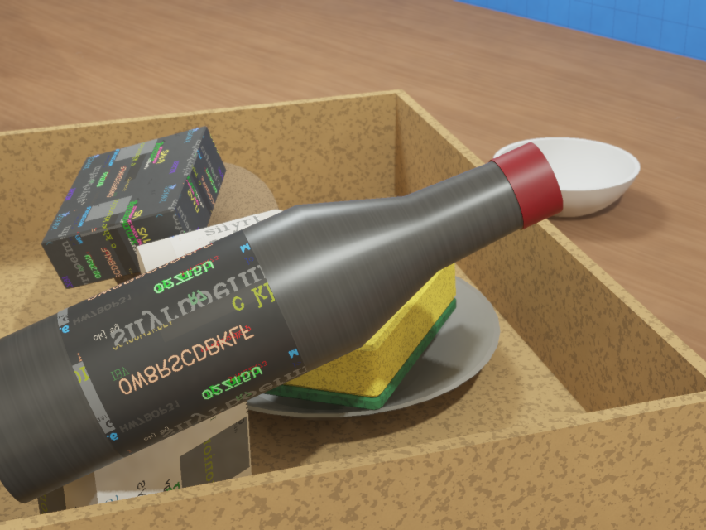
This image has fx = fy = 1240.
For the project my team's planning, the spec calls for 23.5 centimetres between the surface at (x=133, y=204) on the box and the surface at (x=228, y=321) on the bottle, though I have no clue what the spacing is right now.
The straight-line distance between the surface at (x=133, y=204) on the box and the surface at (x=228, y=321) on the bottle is 17.9 centimetres.
